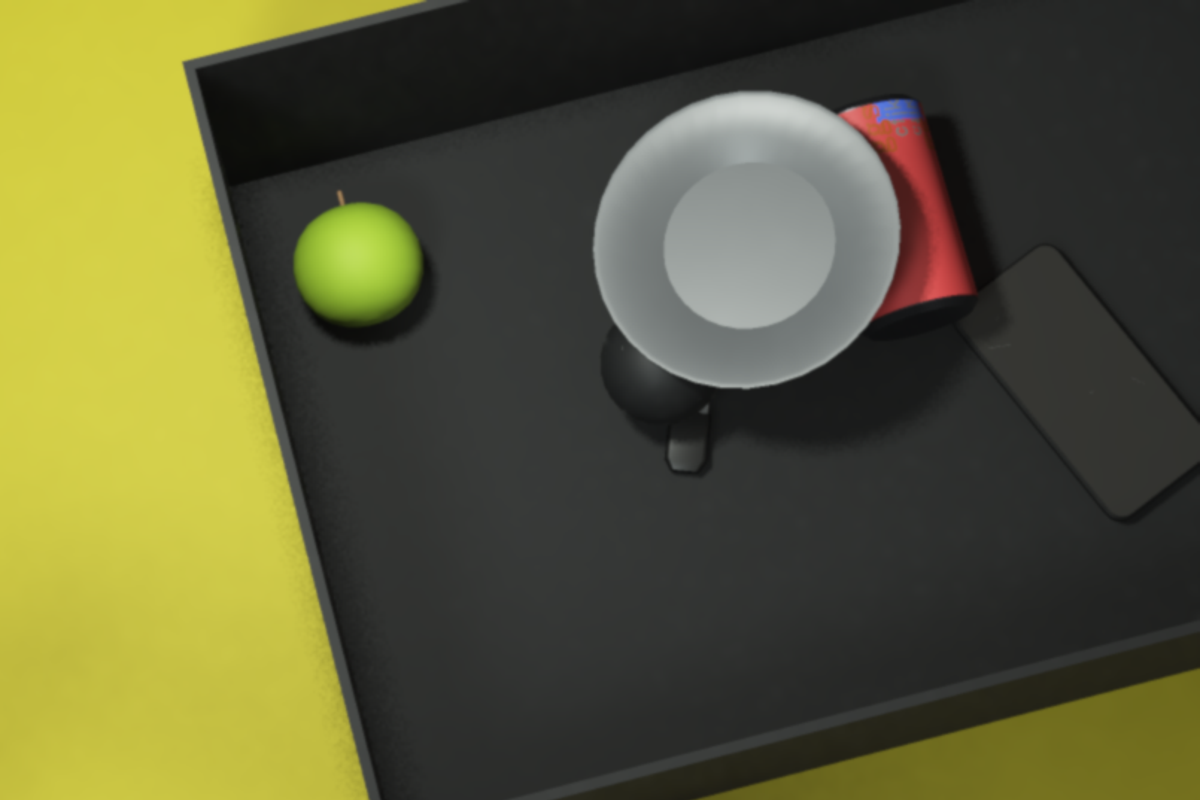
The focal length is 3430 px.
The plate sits 183 cm from the camera.
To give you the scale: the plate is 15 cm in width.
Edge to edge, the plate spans 15 cm.
